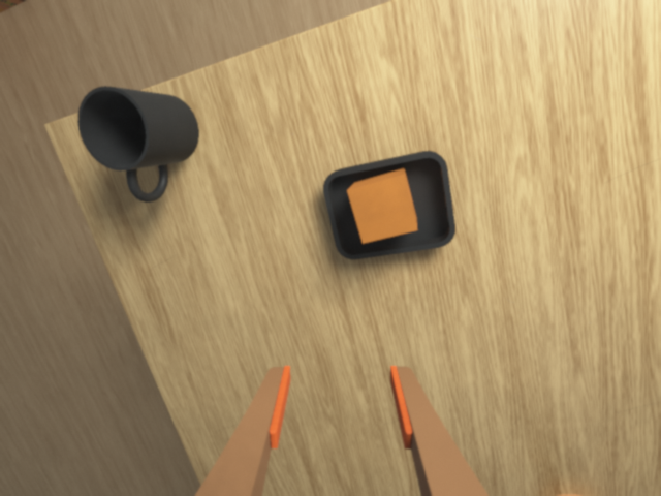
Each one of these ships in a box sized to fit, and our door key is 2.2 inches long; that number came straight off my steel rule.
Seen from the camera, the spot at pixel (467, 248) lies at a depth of 15.1 inches.
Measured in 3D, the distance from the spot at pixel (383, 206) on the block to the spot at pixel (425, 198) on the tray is 2.6 inches.
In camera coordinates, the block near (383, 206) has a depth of 13 inches.
